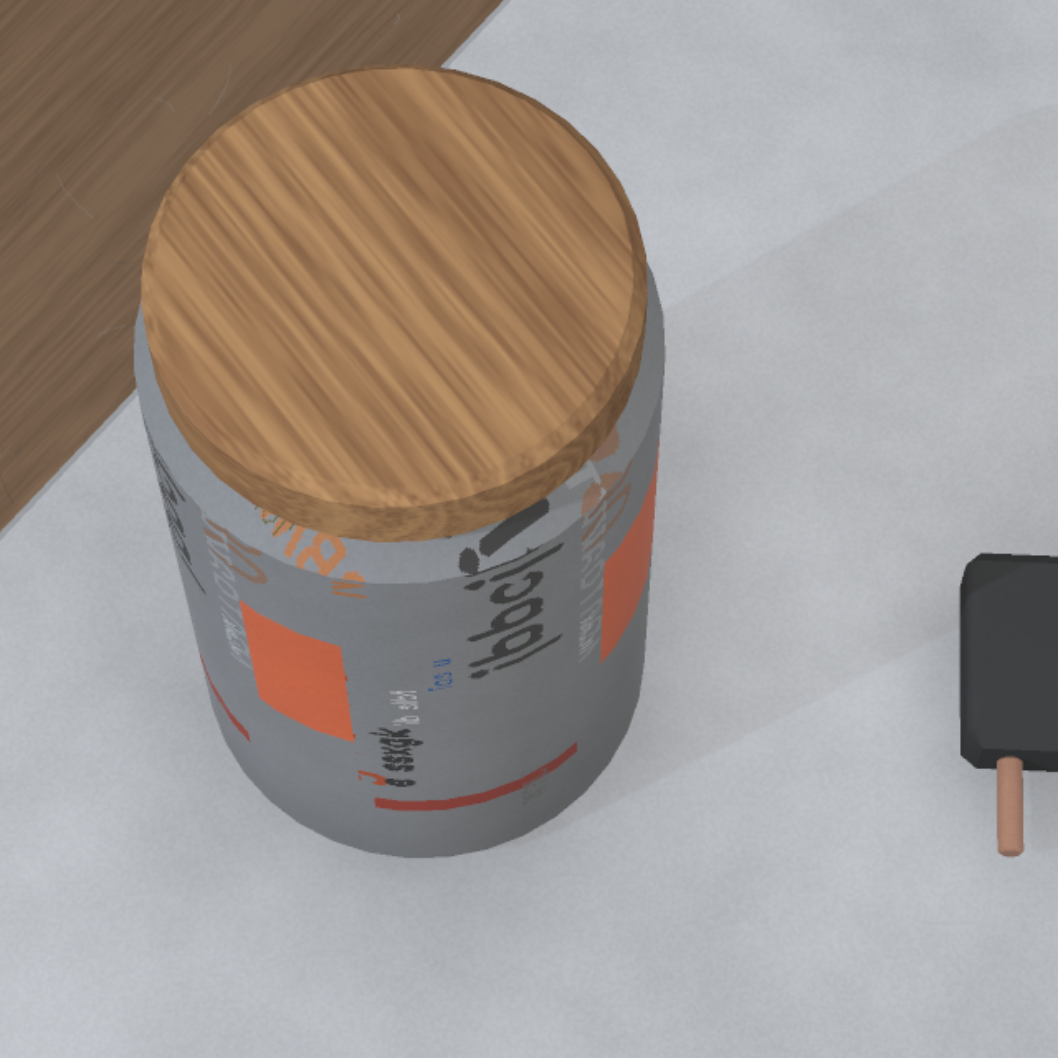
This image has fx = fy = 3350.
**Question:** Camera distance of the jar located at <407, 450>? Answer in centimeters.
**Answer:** Roughly 44cm.

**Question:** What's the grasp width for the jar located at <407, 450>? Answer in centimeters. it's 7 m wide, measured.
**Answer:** I think there's been a mix-up: it looks like 7cm, not 7 m.

